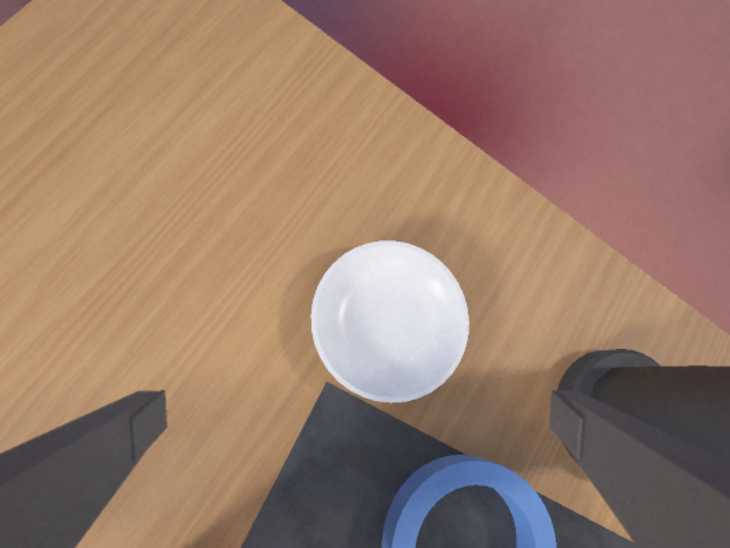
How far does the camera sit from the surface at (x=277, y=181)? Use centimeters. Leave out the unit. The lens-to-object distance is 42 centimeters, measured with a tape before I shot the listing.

42

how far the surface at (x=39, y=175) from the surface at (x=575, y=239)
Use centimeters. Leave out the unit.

48

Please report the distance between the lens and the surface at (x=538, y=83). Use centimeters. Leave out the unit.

176

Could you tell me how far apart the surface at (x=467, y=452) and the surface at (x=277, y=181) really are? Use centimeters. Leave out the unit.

29

